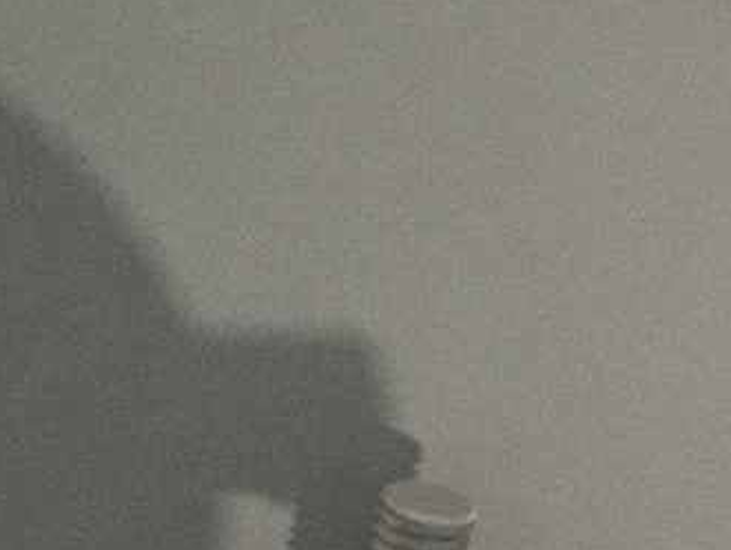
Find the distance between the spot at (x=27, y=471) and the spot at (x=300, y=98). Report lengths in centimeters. 6
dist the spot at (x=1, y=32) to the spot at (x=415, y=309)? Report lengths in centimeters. 6.2
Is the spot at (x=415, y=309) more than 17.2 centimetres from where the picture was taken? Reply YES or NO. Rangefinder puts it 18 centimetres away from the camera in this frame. YES
